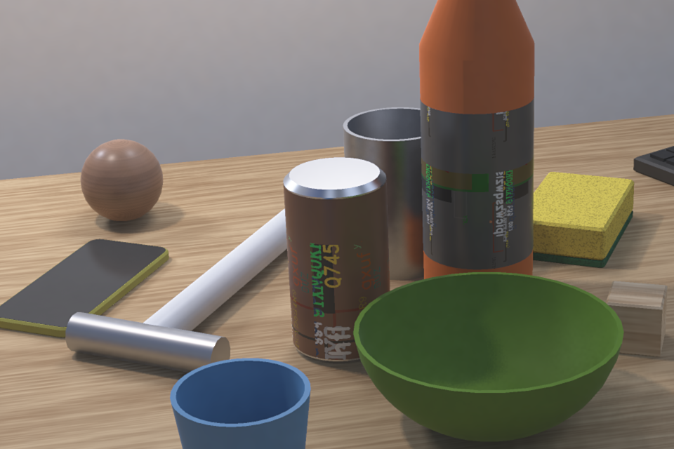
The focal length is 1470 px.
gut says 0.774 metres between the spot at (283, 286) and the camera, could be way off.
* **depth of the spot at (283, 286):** 1.071 metres
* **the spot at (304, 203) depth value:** 0.915 metres
